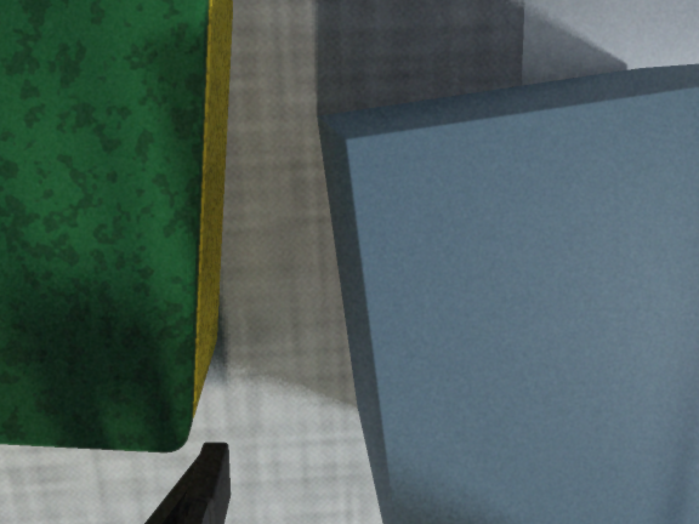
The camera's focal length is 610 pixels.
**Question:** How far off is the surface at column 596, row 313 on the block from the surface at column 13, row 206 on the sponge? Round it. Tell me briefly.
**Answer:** 0.07 metres

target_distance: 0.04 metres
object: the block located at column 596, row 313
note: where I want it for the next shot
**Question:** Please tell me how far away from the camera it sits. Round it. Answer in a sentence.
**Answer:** The camera is 0.07 metres from the block located at column 596, row 313.

